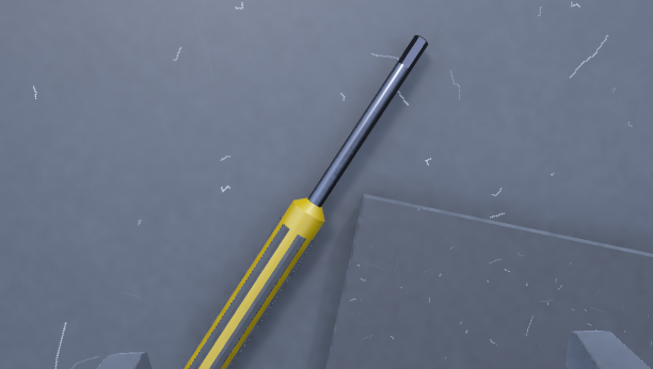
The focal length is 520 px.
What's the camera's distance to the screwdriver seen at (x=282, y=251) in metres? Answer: 0.159
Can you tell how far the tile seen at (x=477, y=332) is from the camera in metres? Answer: 0.165
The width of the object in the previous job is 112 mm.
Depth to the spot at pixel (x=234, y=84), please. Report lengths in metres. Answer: 0.166
